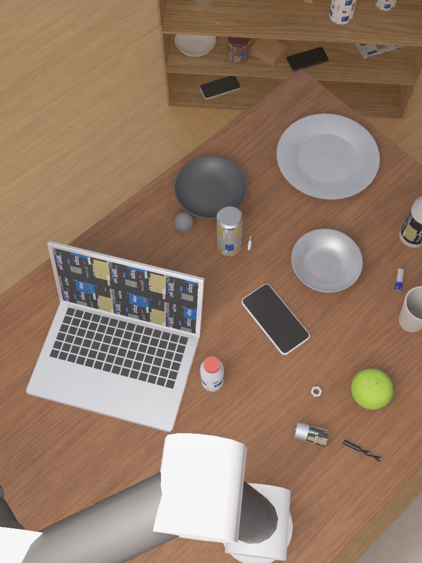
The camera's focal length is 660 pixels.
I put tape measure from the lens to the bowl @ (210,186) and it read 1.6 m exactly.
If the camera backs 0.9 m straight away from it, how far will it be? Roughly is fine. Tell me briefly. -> That would be 2.5 m.
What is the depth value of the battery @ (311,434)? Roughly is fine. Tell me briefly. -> Depth: 1.3 m.
